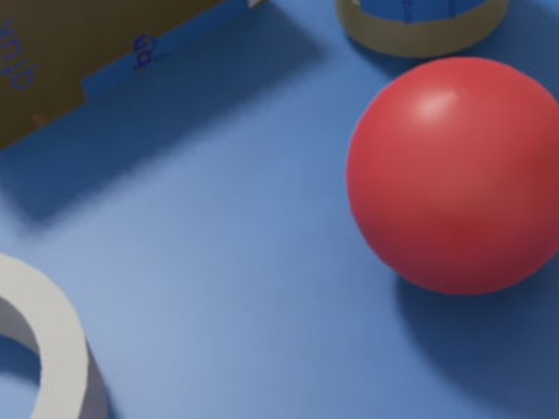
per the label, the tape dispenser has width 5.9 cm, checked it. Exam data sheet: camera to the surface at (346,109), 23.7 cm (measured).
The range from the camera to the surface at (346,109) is 23.7 cm.
